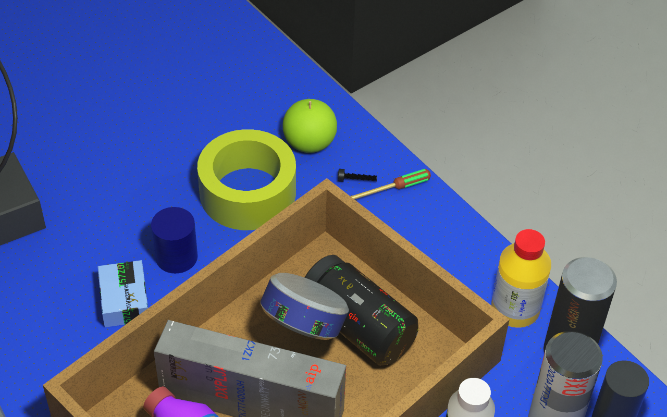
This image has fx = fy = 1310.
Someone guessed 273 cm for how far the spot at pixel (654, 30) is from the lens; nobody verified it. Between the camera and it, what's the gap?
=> Around 289 cm.
